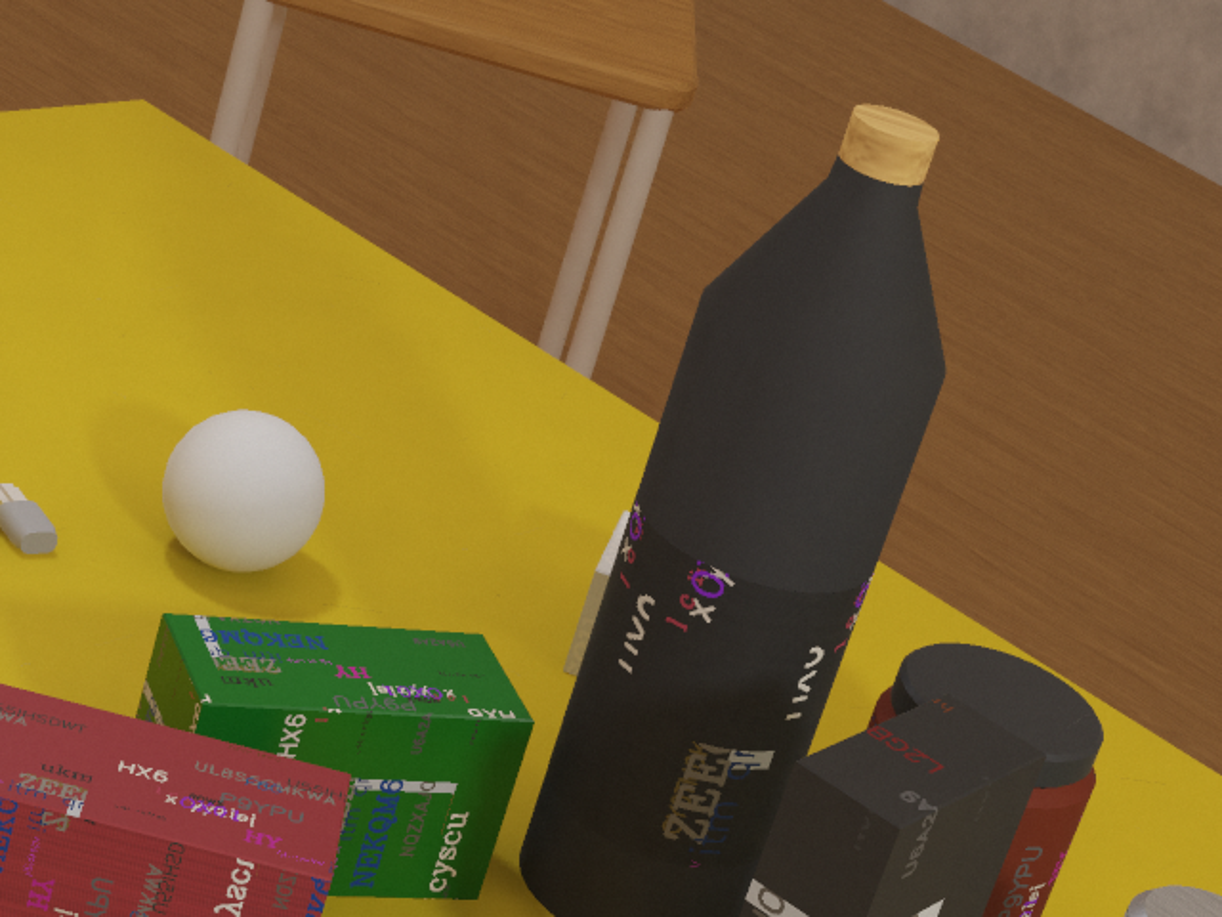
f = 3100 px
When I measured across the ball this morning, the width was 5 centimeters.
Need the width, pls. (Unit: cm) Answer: 5 centimeters
